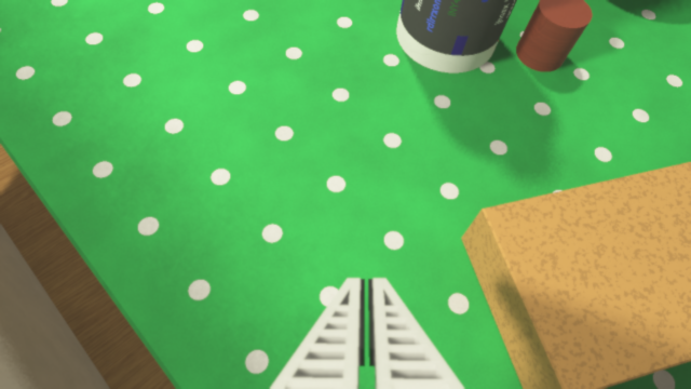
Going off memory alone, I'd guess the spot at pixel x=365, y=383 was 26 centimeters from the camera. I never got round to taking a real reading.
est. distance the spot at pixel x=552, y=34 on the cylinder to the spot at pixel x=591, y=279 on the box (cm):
15.7
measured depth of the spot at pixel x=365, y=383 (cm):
21.2
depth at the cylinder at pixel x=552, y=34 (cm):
28.4
